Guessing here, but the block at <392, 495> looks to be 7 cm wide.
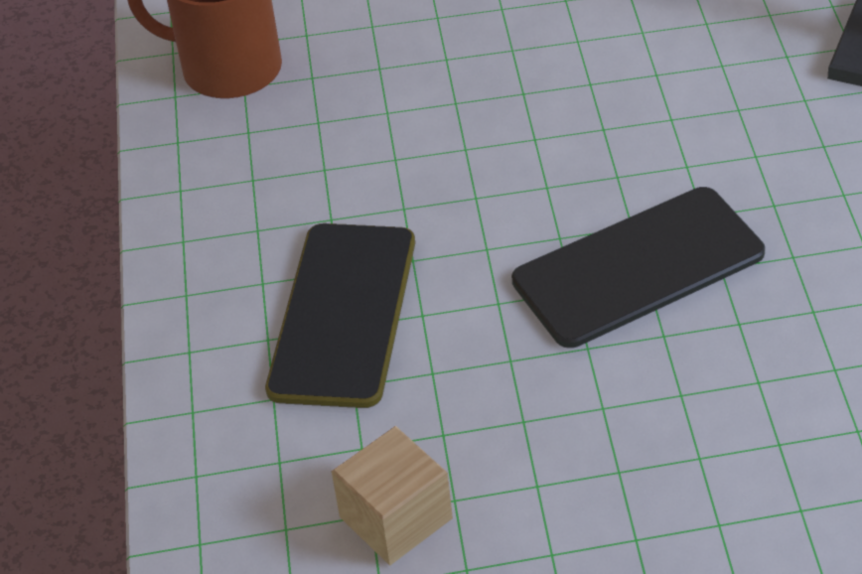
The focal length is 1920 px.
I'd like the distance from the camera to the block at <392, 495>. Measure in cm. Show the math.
Physical size ≈ 6.3 cm
Endpoints: (349, 526), (435, 462)
Size in pixels = √((435 − 349)² + (526 − 462)²) = 107 px
Distance from the camera = focal length × physical size ÷ size in pixels = 1920 × 6.3 ÷ 107 = 113.0 cm
